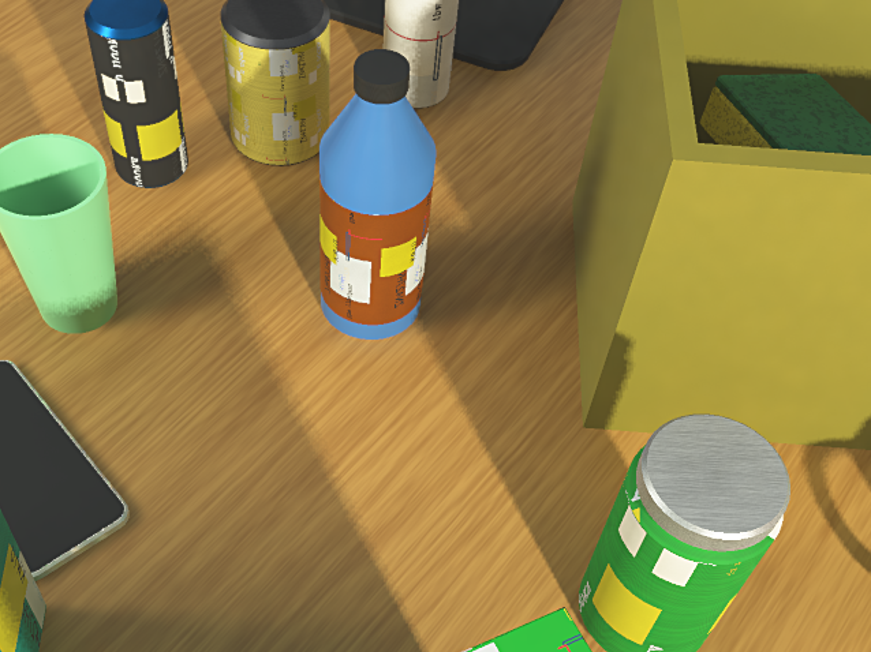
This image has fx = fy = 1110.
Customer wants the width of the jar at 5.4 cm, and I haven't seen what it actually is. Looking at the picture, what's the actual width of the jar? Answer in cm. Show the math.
Distance from the camera ≈ 51.8 cm
Edges: (616, 498), (744, 583)
Apparent span = √((744 − 616)² + (583 − 498)²) = 154 px
True span = distance from the camera × apparent span / focal length = 51.8 × 154 / 1110 = 7.2 cm
